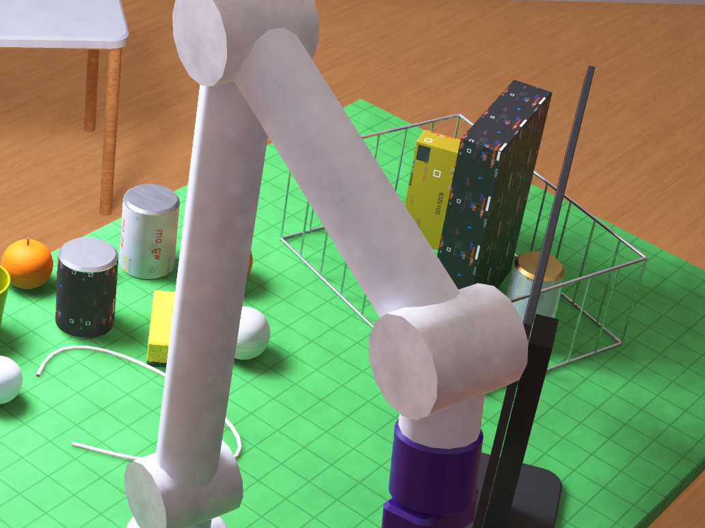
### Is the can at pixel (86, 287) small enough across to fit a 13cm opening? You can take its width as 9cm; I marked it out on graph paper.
yep

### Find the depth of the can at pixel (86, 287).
247cm from the camera.

